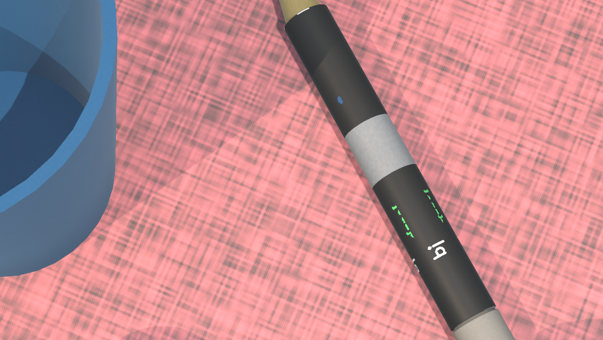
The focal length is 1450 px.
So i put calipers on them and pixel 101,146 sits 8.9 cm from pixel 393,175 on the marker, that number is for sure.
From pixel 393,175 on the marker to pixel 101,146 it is 8.9 cm.
